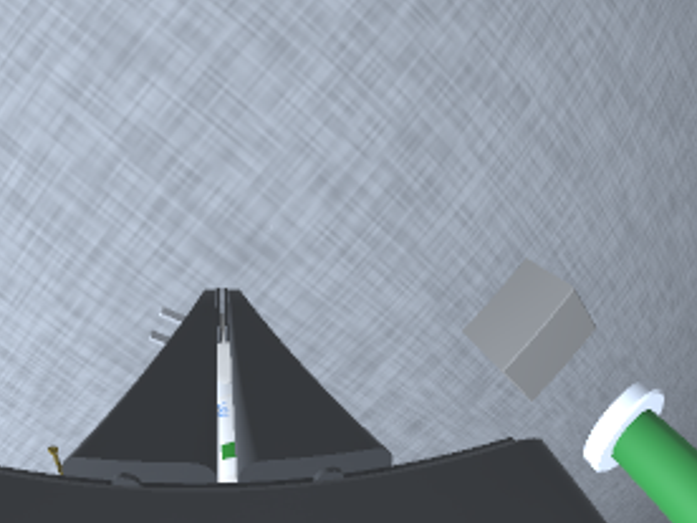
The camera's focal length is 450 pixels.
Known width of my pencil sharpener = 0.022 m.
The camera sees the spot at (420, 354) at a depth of 0.234 m.
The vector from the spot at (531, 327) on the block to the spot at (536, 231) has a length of 0.054 m.
